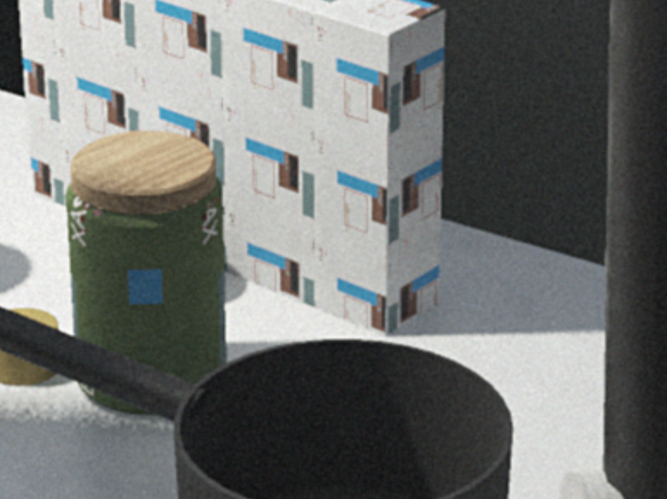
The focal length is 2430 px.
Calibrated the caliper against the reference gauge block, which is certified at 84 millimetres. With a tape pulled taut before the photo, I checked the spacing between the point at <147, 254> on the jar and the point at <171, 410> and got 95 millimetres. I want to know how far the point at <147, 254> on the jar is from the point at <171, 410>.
It comes to 95 millimetres.
